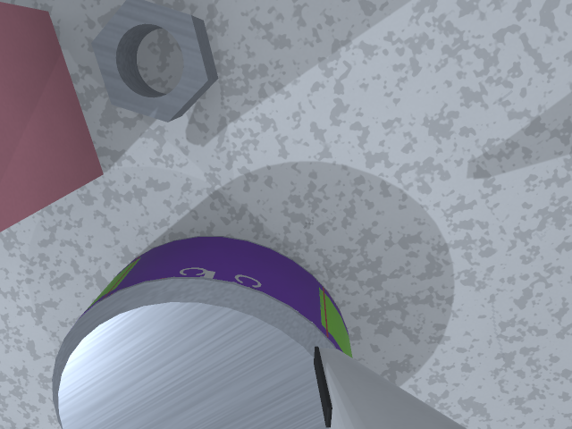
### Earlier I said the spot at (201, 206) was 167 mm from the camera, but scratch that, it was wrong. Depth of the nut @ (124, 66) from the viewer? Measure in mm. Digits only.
106

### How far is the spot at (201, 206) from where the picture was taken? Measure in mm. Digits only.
128

